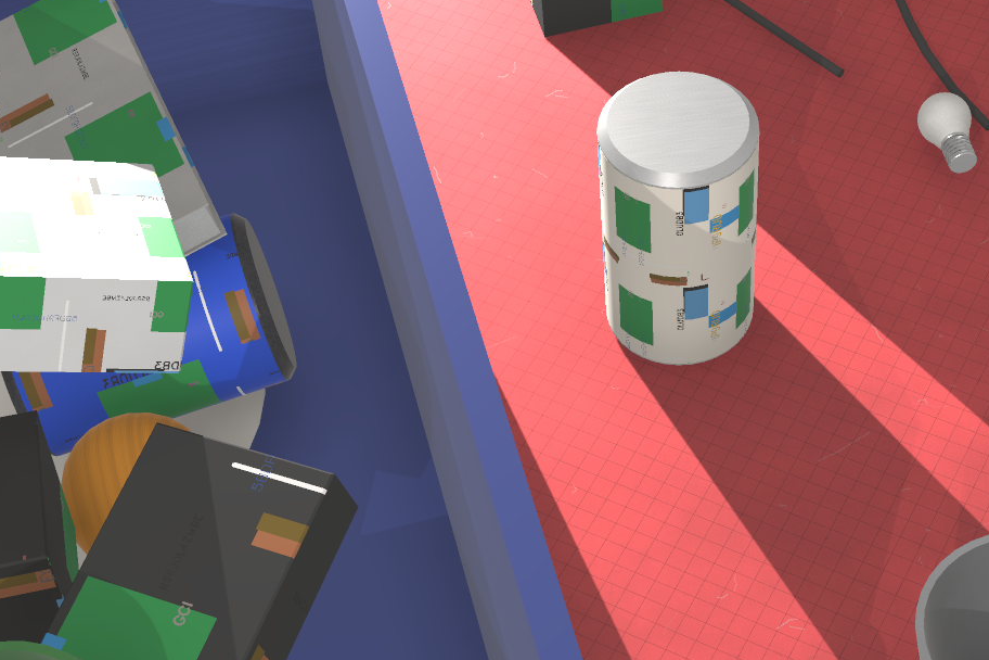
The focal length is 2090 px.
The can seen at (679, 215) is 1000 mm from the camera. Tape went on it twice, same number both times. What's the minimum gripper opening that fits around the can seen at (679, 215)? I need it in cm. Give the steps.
Distance from the camera ≈ 100.0 cm (as stated)
Edges: (602, 218), (756, 218)
Apparent size = 756 − 602 = 154 px
True size = distance from the camera × apparent size / focal length = 100.0 × 154 / 2090 = 7.4 cm
